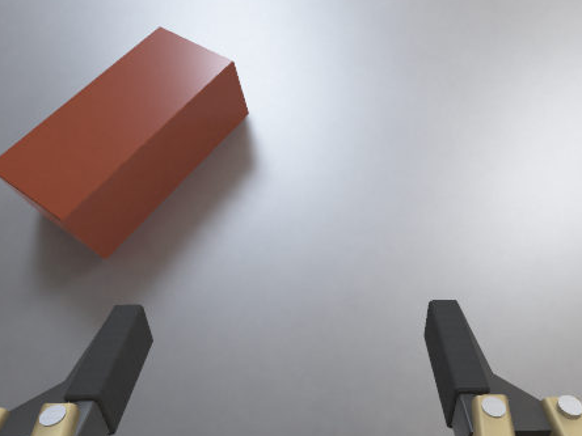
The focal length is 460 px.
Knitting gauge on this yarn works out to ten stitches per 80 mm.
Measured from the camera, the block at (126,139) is 224 mm away.
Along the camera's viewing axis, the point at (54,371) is 212 mm out.
